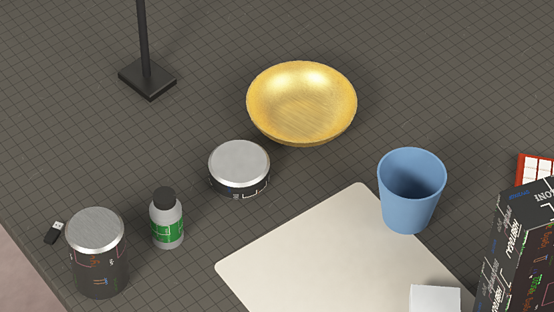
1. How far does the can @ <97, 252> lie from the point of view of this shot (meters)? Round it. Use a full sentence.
Along the camera's viewing axis, the can @ <97, 252> is 1.6 m out.
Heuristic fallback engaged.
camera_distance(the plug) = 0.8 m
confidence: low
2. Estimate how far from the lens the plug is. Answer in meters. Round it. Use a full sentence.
The plug has a depth from the camera of 1.7 m.
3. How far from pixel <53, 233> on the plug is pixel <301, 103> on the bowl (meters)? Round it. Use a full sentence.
The straight-line distance between pixel <301, 103> on the bowl and pixel <53, 233> on the plug is 0.4 m.
